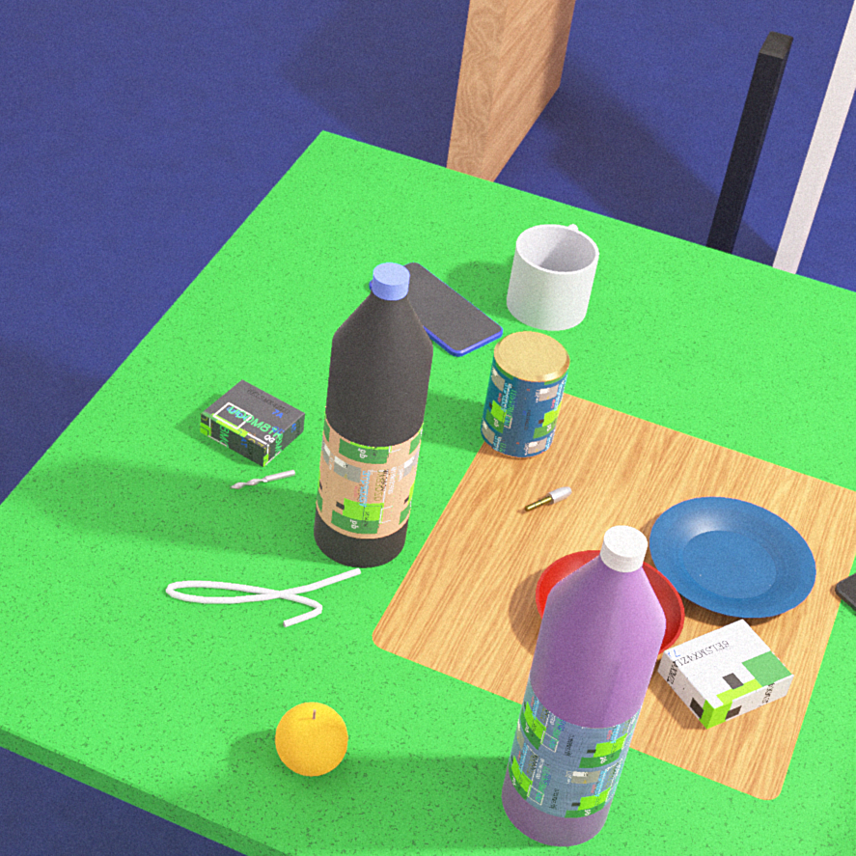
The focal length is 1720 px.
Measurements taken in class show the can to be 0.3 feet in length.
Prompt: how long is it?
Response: 0.3 feet, as you mentioned.

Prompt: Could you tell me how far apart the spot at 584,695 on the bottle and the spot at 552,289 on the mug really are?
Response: Straight line: 1.6 feet.

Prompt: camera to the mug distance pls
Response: That's 4.4 feet.

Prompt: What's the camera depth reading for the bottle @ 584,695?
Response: 3 feet from the camera.

